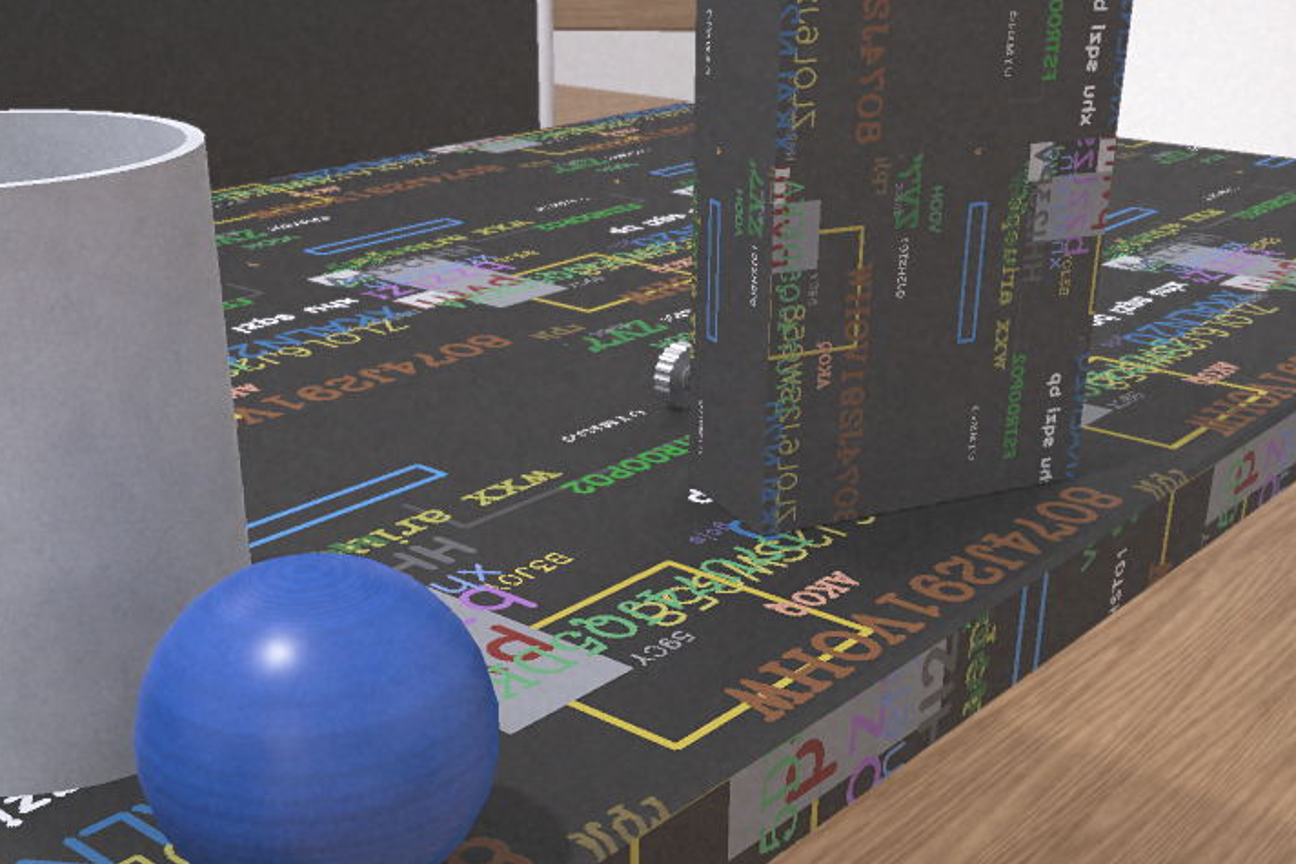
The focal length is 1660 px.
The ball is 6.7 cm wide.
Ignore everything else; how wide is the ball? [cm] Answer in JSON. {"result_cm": 6.7}
